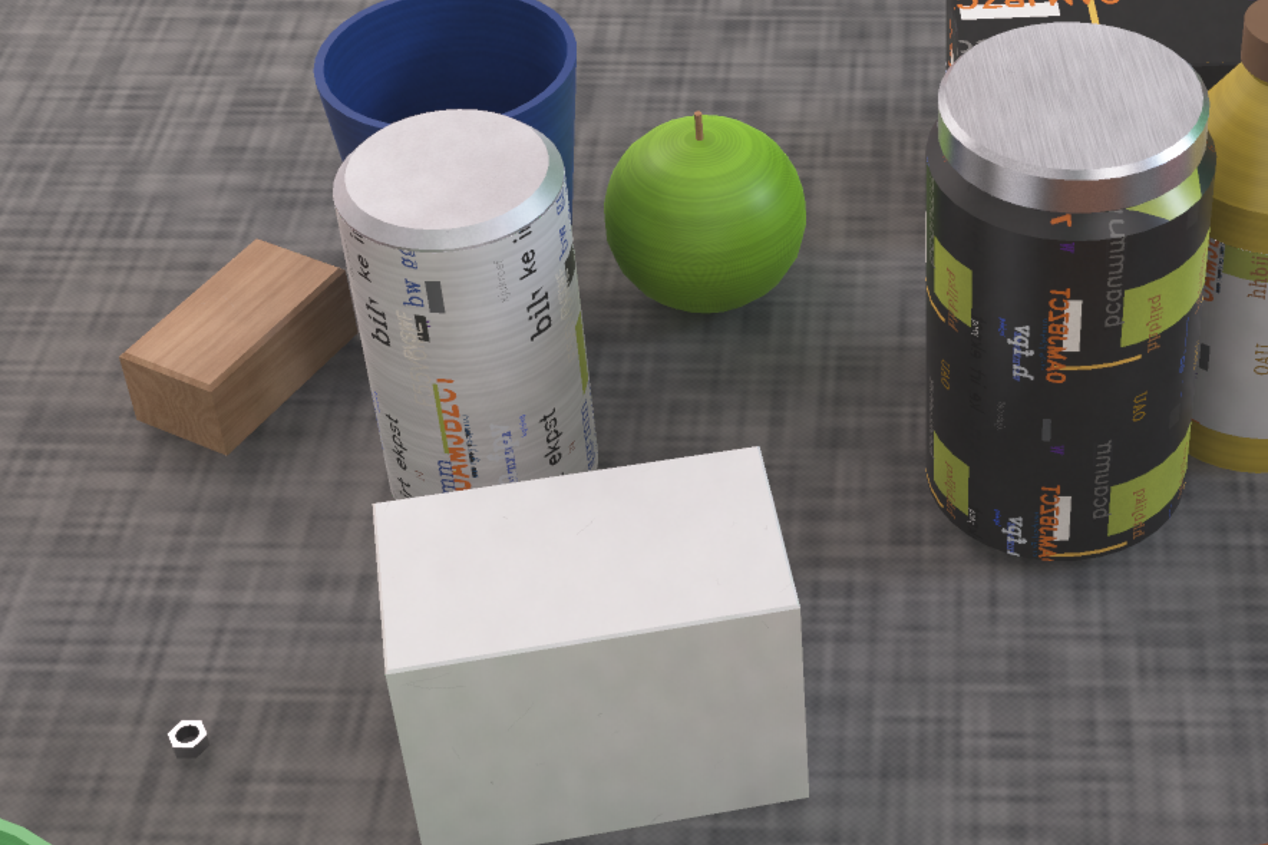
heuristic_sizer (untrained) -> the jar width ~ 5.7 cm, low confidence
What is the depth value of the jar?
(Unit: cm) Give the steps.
Actual size ≈ 8.0 cm
Edges: (925, 289), (1202, 292)
Apparent size = √((1202 − 925)² + (292 − 289)²) = 277 px
Focal length ≈ 2460 px
Distance from the camera = focal length × actual size / apparent size = 2460 × 8.0 / 277 = 71.0 cm
